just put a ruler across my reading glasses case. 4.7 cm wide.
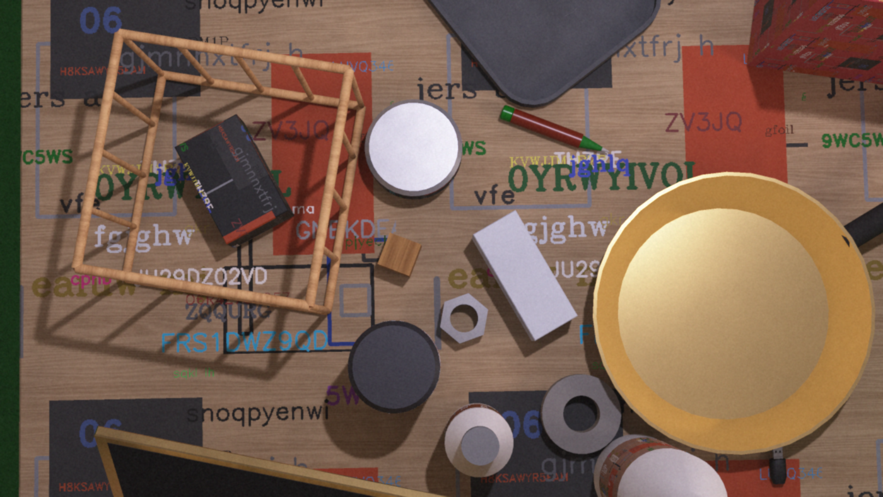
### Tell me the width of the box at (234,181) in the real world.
roughly 6.2 cm

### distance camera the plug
Around 108.8 cm.

